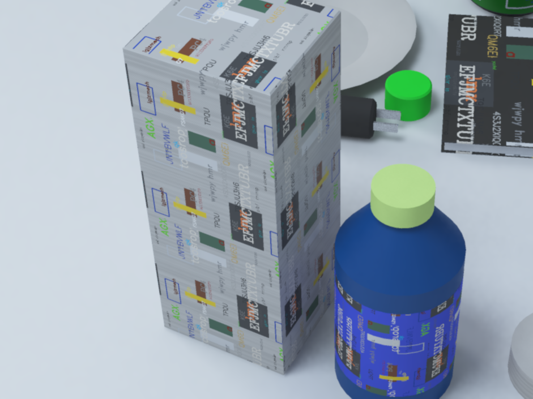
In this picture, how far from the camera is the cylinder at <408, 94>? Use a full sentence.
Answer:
The cylinder at <408, 94> sits 79.7 cm from the camera.
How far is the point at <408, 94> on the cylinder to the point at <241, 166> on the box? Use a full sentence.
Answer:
The straight-line distance between the point at <408, 94> on the cylinder and the point at <241, 166> on the box is 25.6 cm.
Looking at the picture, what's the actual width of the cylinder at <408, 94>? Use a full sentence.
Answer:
The span of the cylinder at <408, 94> from edge to edge is 3 cm.
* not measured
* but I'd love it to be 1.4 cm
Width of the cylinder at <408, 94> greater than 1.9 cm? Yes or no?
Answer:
Yes
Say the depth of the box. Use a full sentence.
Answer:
The box has a depth from the camera of 56.4 cm.
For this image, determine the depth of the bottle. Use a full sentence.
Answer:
The bottle is at a depth of 57.6 cm.
